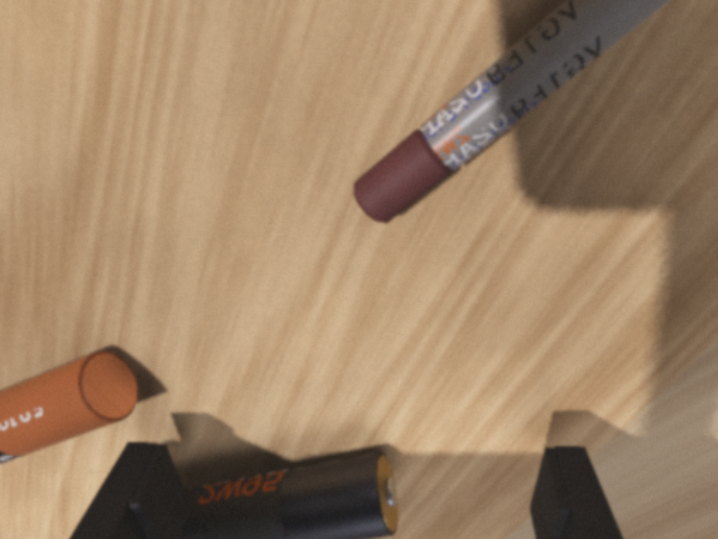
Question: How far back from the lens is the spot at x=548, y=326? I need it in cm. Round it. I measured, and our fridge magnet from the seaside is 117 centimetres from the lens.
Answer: 10 centimetres

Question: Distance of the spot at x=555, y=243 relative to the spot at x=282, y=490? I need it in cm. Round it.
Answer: 8 centimetres

